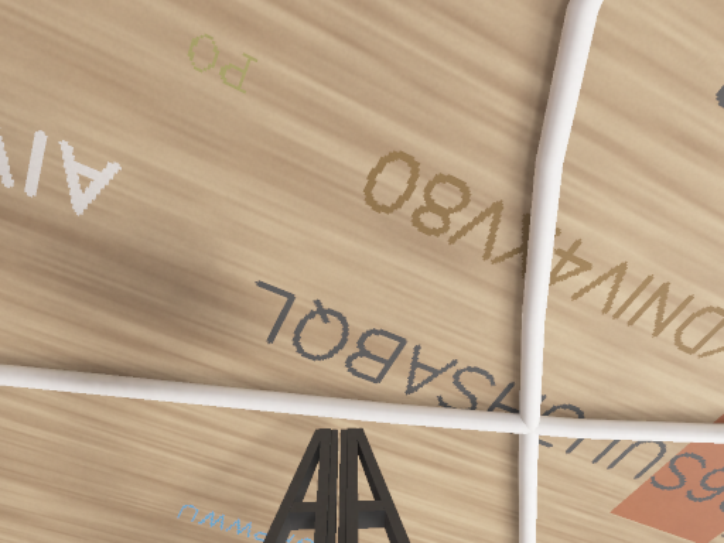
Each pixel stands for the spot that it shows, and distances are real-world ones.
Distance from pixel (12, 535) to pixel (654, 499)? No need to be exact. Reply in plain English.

The distance is about 25cm.

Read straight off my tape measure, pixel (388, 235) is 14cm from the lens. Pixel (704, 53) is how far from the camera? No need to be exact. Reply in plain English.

12cm.

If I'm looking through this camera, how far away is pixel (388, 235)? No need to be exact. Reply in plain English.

Using the given value, 14cm.

